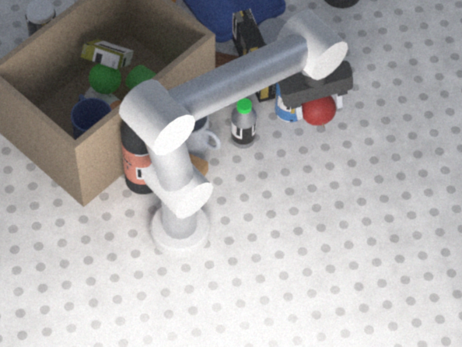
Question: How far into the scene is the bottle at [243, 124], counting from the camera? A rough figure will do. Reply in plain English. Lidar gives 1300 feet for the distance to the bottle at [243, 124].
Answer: 1300 feet can't be right. It looks like about 9 feet.

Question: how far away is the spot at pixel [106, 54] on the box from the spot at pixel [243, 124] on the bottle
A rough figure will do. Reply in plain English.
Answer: Somewhere around 1 foot.

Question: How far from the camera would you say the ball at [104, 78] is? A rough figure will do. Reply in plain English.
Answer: The depth is 9 feet.

